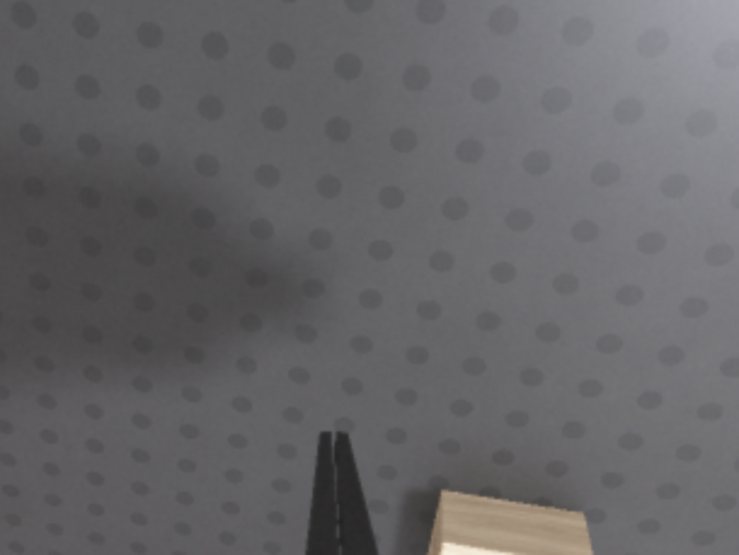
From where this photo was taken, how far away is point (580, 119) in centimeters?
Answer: 17.2 cm
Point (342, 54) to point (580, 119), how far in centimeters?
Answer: 5.4 cm
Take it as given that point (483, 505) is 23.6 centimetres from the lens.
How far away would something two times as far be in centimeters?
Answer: 47.2 cm
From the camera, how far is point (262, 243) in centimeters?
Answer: 19.5 cm
